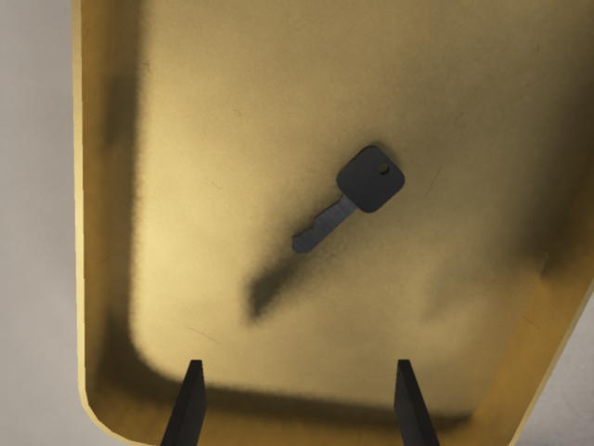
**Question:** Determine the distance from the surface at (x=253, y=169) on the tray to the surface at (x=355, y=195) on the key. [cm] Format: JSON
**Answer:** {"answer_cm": 3.7}

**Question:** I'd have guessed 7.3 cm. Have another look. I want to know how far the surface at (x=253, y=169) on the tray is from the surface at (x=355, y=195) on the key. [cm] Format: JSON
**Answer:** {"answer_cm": 3.7}

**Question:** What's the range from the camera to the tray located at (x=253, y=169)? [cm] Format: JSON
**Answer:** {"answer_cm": 15.4}

